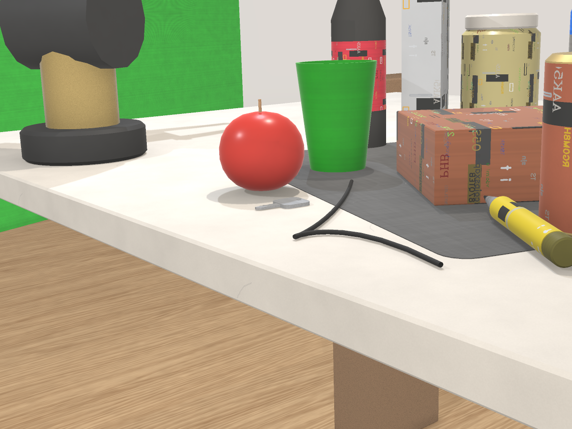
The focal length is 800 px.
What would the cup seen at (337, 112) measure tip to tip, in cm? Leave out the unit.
10.2
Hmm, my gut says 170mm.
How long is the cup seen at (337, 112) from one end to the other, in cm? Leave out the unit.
10.2
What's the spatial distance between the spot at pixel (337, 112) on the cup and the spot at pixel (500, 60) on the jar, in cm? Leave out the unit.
20
